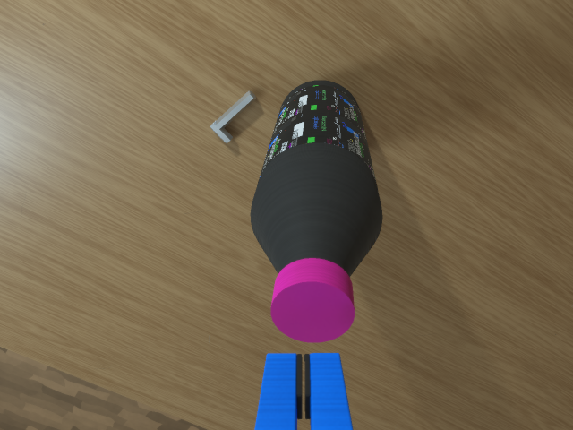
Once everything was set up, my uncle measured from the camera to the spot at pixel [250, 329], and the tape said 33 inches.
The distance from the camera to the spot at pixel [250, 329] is 33 inches.
